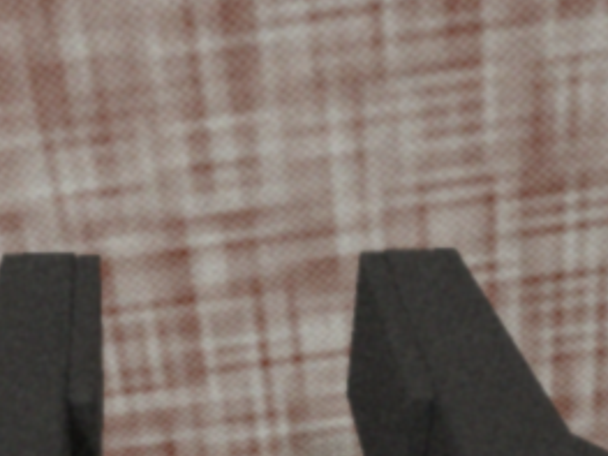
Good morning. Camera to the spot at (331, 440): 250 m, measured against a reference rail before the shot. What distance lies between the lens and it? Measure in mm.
250 m can't be right. It looks like about 250 millimetres.

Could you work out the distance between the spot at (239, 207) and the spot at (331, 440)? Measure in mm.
approximately 61 millimetres

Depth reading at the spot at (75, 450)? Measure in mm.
approximately 95 millimetres

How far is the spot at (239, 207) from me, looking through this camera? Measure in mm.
approximately 218 millimetres

